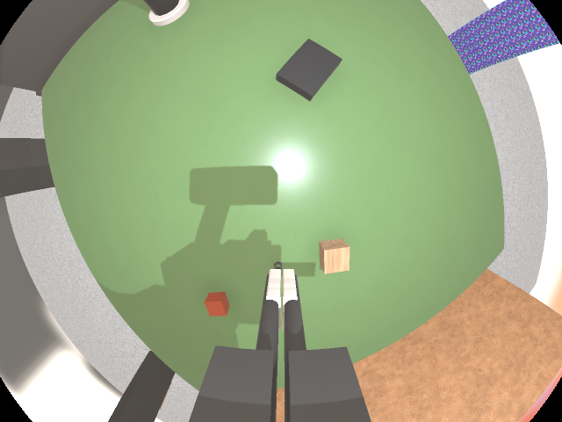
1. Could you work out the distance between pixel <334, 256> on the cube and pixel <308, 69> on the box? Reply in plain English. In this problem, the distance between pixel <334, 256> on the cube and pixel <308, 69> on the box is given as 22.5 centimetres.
From what you told me, 22.5 centimetres.
